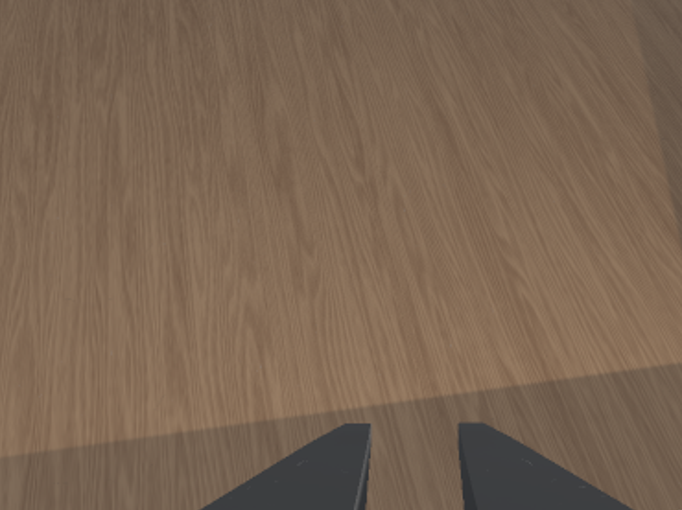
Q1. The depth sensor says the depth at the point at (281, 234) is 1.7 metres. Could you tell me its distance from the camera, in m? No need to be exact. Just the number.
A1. 1.7

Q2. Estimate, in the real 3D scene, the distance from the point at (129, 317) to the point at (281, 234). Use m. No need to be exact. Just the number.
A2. 0.3

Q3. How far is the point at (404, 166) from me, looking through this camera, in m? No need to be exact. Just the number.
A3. 1.9

